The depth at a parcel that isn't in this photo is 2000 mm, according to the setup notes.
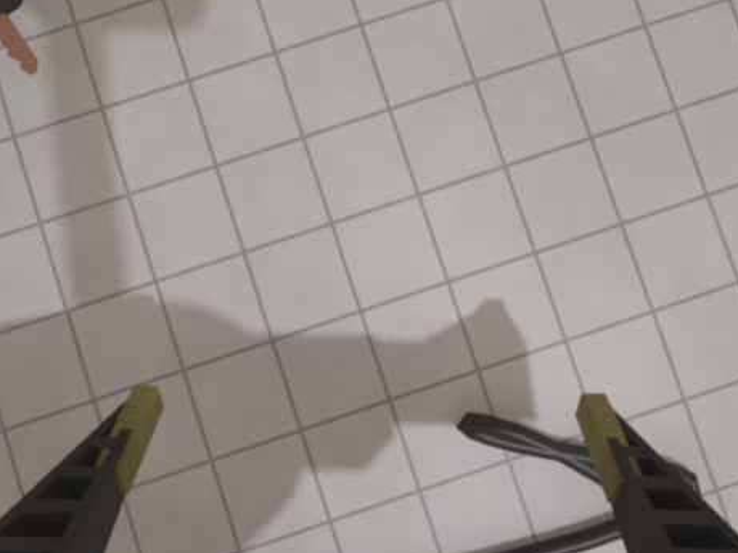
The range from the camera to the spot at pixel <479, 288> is 192 mm.
